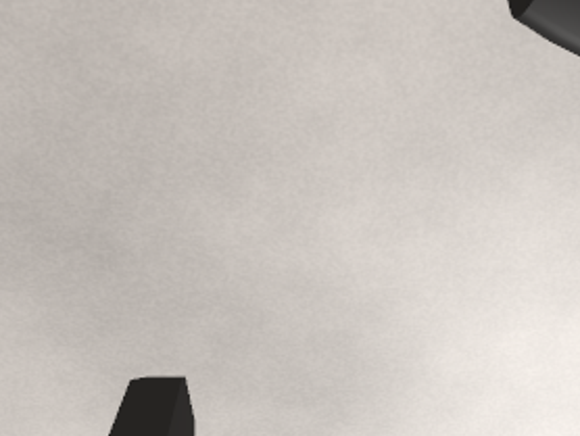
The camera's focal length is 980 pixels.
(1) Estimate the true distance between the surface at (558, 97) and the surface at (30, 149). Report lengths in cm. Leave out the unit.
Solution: 8.1
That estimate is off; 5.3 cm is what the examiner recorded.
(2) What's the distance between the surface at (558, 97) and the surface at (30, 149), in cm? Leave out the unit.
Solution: 5.3
